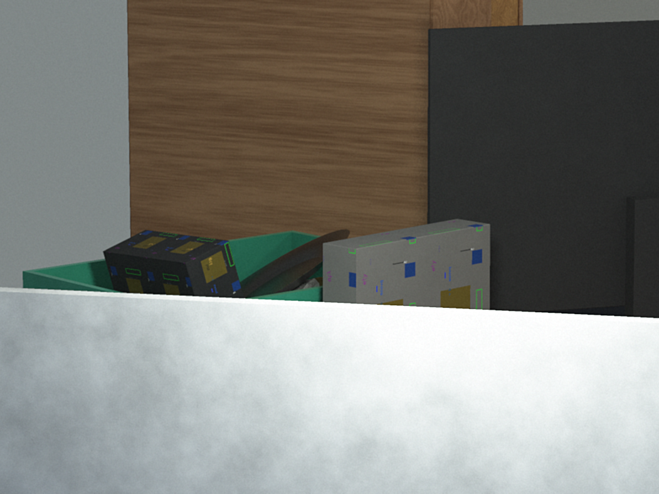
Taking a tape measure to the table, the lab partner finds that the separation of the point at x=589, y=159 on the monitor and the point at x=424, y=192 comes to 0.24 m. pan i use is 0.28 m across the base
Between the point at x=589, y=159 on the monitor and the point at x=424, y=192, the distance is 0.24 m.
